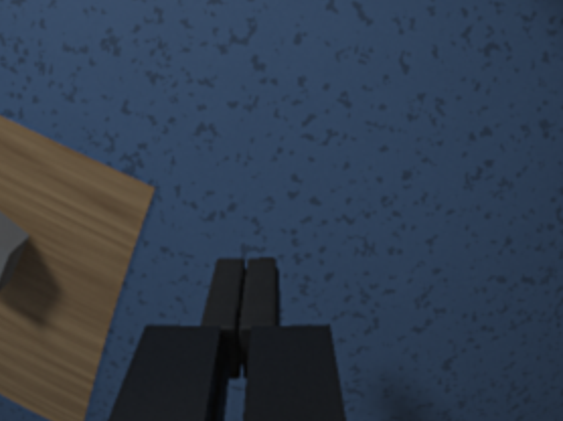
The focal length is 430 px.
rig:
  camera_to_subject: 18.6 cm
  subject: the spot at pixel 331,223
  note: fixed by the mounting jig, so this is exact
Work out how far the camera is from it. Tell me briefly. Using the given value, 18.6 cm.
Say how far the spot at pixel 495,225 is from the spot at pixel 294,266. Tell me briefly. I get 9.5 cm.
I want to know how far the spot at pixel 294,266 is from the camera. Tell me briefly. Depth: 19.5 cm.
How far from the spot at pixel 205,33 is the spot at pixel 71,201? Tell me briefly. 9.8 cm
